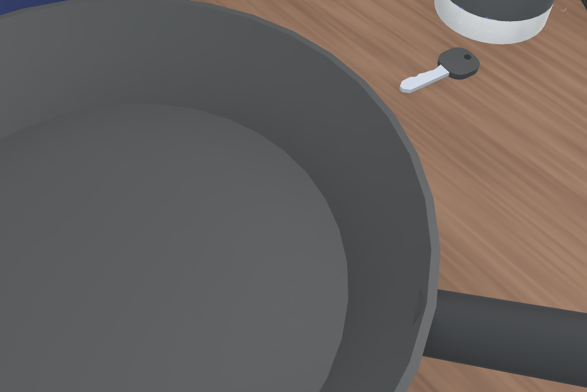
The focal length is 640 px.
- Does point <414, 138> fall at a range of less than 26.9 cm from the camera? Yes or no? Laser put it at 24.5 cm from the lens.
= Yes
